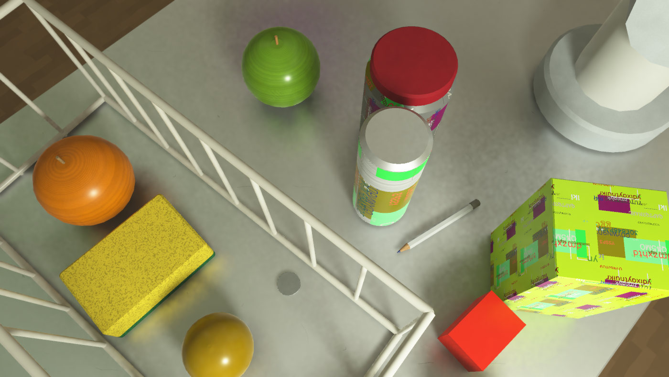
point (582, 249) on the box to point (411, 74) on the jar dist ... 17.6 cm
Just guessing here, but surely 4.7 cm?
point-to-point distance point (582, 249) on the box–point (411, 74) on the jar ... 17.6 cm
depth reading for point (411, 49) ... 37.9 cm
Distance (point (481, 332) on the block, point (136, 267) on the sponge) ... 29 cm
